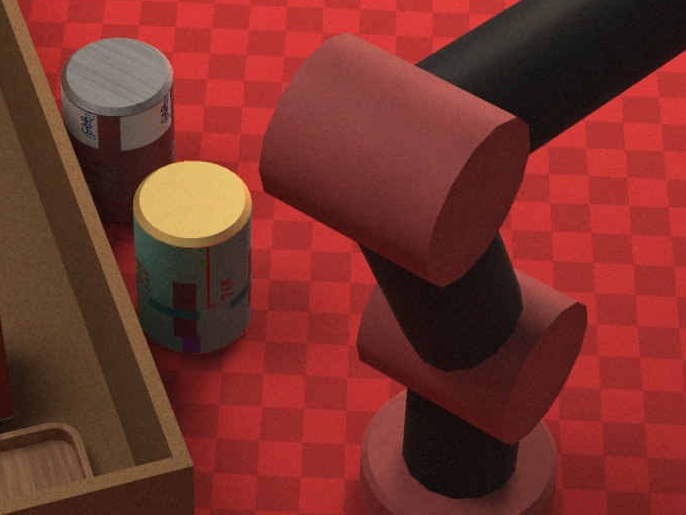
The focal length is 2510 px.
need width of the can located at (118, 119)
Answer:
about 0.07 metres
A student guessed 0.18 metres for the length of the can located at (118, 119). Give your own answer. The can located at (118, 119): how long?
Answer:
about 0.13 metres
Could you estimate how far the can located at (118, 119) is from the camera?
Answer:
about 1.62 metres
